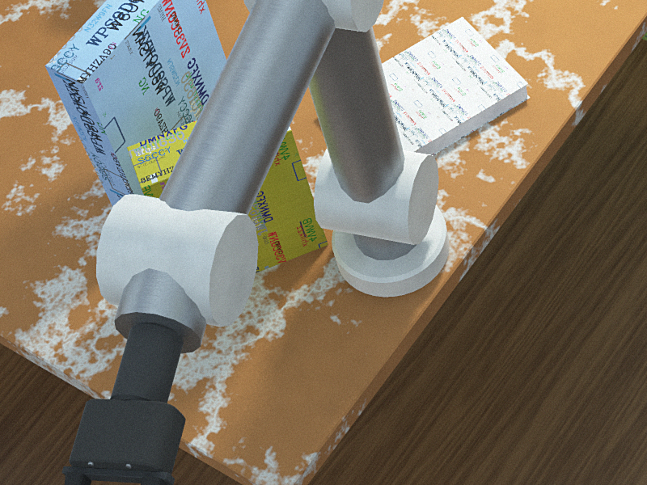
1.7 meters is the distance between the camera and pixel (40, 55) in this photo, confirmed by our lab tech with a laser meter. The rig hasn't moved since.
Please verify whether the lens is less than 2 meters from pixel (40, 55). yes
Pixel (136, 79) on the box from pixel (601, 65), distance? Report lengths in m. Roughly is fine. about 0.4 meters
